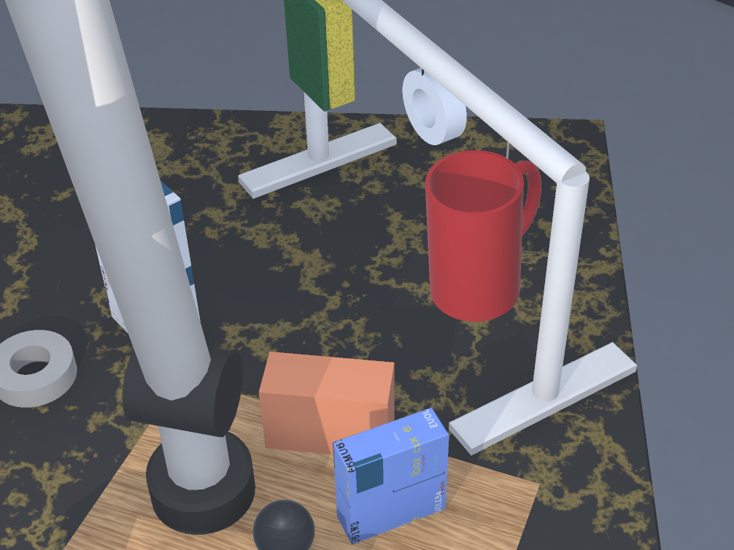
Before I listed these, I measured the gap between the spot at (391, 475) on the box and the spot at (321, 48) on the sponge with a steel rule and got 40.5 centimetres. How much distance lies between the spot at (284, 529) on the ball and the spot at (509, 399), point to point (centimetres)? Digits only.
23.6
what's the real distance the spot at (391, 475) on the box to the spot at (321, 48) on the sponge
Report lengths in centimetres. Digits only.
40.5
